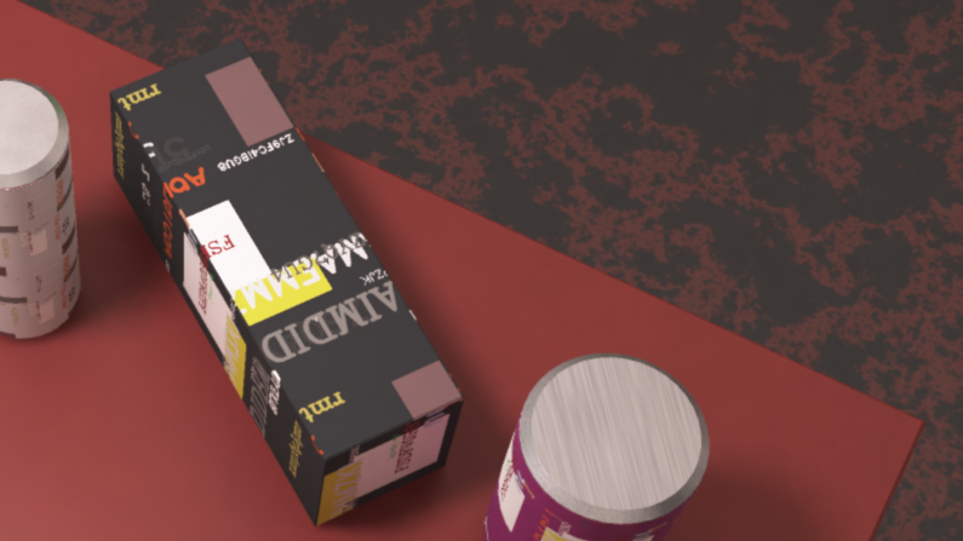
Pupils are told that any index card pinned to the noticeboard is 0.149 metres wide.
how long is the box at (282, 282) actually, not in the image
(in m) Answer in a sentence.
The overall length of the box at (282, 282) works out to 0.213 metres.

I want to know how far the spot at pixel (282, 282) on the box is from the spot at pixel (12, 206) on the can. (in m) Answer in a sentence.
The direct distance between the spot at pixel (282, 282) on the box and the spot at pixel (12, 206) on the can works out to 0.121 metres.

